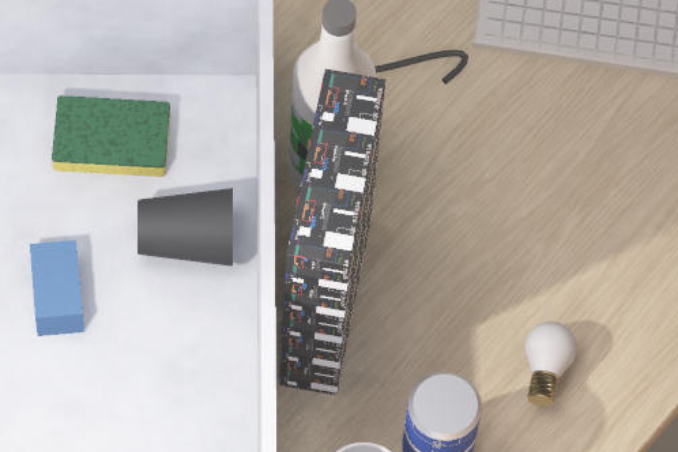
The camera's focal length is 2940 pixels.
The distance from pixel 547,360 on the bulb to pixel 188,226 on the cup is 0.36 m.
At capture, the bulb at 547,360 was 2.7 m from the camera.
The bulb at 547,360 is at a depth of 2.7 m.
